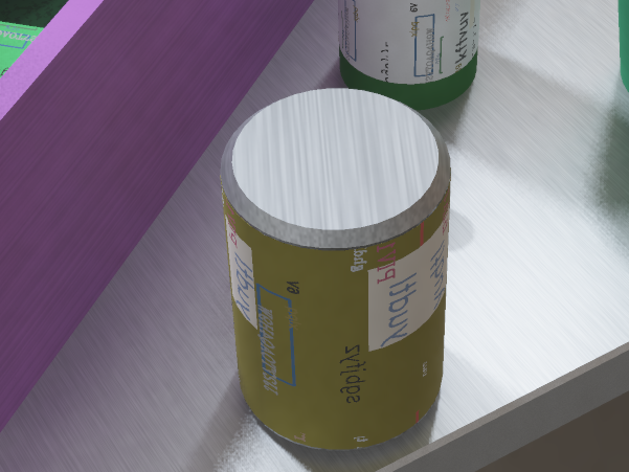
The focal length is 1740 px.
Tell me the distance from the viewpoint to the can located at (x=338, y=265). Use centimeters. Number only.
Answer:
53.7
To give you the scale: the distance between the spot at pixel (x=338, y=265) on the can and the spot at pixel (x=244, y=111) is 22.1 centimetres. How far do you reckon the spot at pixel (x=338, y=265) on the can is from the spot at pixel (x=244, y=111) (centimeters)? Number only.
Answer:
22.1
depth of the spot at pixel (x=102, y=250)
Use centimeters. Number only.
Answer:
68.3
